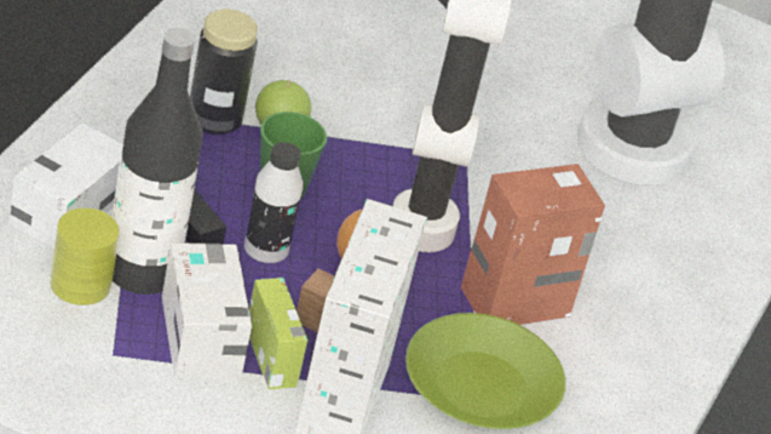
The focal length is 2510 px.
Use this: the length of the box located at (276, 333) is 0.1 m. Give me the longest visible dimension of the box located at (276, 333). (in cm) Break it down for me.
Actual size = 10.0 cm (given)
No estimate is needed, so the answer is 10.0 cm.
